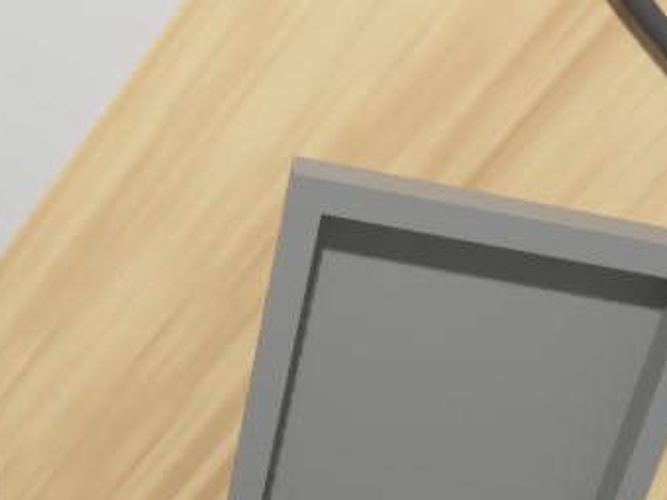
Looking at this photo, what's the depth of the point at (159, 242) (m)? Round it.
0.2
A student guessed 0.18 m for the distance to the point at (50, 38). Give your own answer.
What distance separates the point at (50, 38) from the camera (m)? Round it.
0.19
